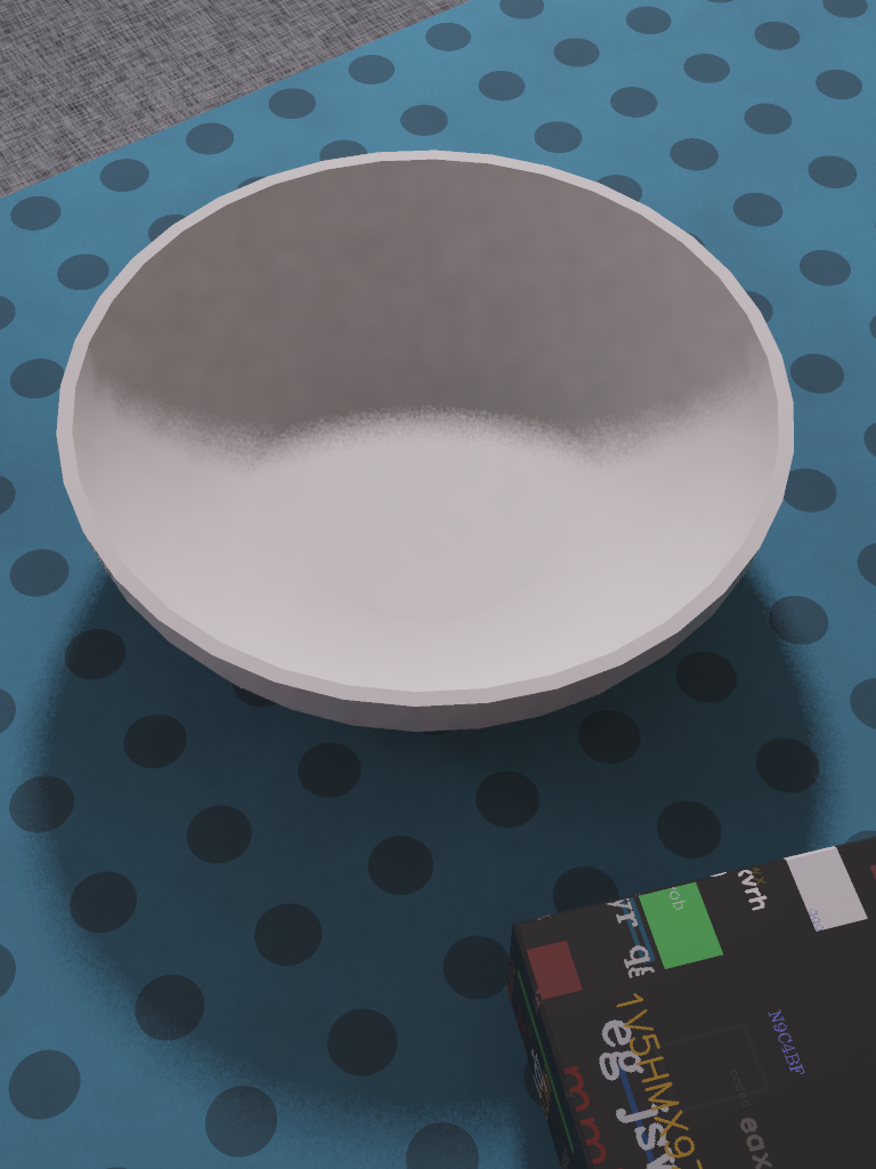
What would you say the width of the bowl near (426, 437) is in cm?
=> 14.2
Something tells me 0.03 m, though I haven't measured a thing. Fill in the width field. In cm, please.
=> 14.2
